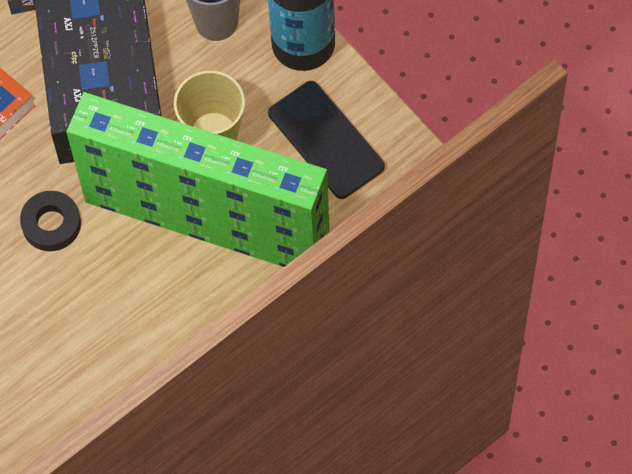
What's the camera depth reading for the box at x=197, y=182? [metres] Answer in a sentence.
Measured from the camera, the box at x=197, y=182 is 2.69 m away.

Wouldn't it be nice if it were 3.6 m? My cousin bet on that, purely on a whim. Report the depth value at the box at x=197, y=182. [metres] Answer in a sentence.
Seen from the camera, the box at x=197, y=182 lies at a depth of 2.69 m.

